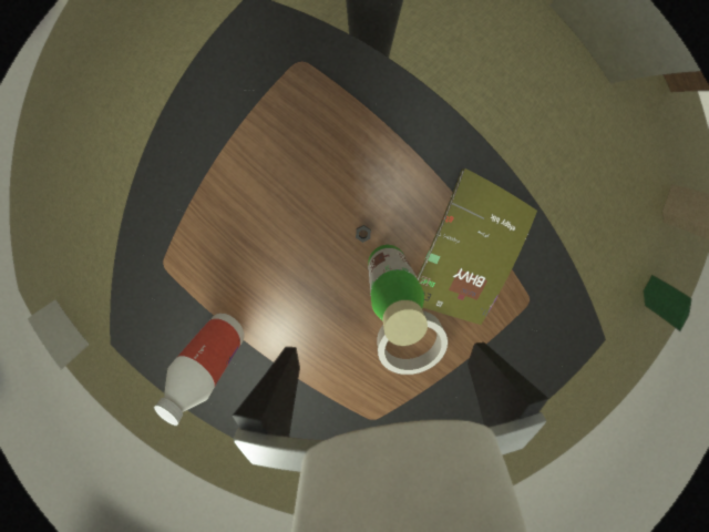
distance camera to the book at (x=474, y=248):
26.8 cm.
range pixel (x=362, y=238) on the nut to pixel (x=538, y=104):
118 cm.
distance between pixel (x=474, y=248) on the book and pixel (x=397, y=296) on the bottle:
15 cm.
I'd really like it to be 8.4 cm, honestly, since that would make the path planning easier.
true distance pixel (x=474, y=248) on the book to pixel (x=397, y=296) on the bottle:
15 cm.
